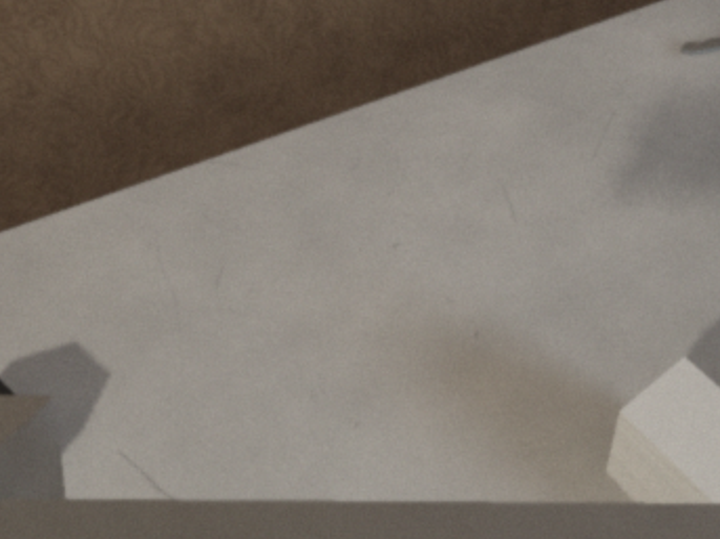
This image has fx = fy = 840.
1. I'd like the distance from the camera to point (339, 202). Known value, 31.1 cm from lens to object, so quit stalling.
31.1 cm
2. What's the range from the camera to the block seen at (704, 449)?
about 19.9 cm
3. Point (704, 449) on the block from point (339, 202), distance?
about 16 cm
